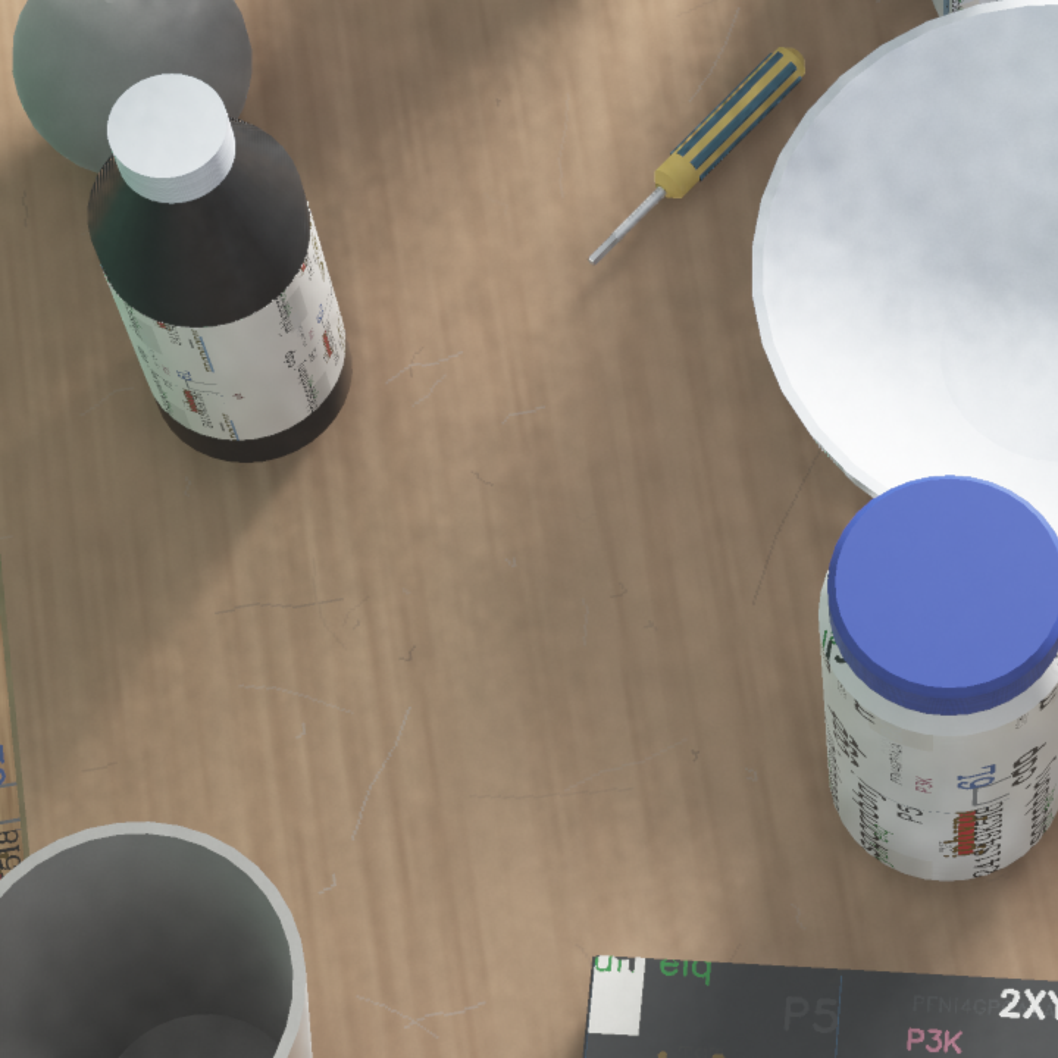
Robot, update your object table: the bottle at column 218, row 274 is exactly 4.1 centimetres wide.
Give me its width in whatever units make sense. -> It's 4.1 centimetres.
